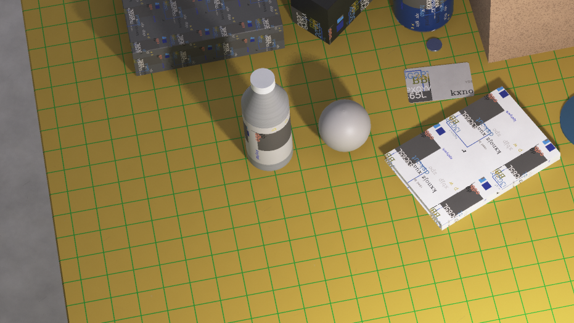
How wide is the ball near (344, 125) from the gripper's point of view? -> I'd put it at 0.06 m.
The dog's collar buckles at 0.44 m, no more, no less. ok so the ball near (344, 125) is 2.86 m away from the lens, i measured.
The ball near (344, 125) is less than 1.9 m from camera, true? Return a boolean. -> False
